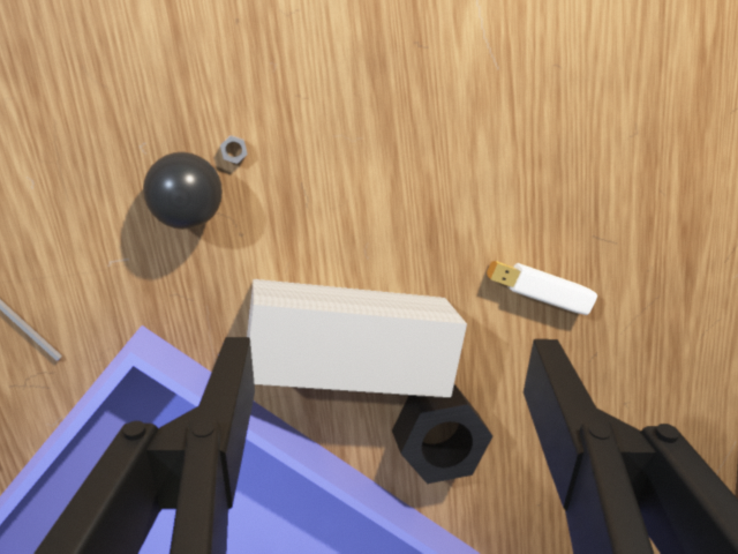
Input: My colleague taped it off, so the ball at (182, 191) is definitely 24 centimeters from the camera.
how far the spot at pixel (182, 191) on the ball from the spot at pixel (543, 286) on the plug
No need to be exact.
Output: Roughly 17 centimeters.
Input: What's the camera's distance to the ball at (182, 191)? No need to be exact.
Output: 24 centimeters.
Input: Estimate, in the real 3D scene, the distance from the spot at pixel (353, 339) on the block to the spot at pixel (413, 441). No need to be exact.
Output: Roughly 7 centimeters.
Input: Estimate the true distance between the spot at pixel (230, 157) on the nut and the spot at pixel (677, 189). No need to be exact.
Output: Roughly 21 centimeters.
